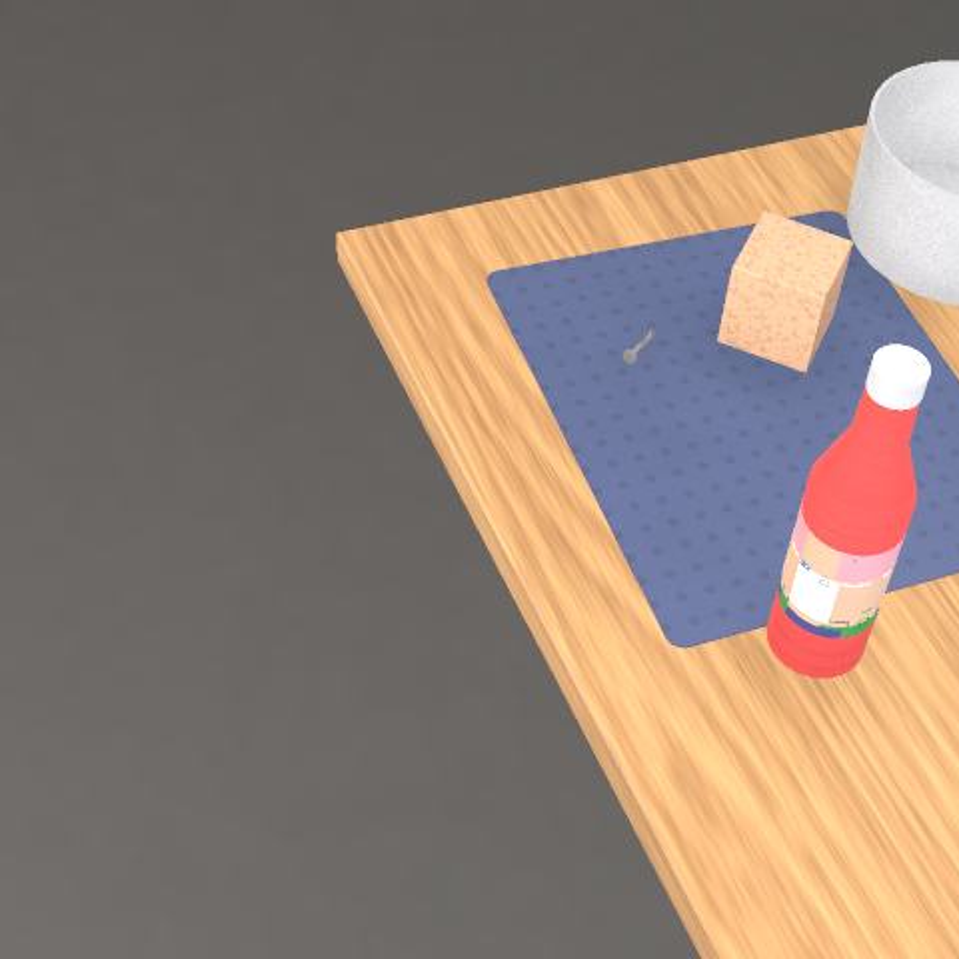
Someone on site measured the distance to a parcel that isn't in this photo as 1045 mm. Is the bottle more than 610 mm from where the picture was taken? Yes
